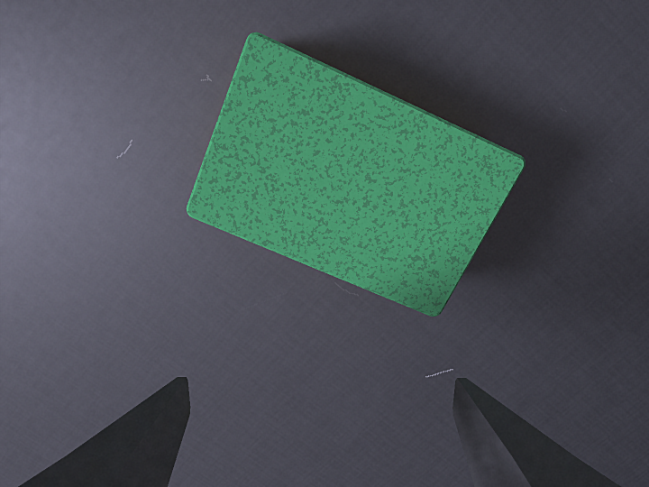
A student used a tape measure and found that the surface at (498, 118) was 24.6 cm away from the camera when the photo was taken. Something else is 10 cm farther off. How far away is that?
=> 34.6 cm
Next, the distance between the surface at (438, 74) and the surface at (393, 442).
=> About 22.6 cm
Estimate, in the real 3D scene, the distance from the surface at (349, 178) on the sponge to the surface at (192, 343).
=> About 15.1 cm
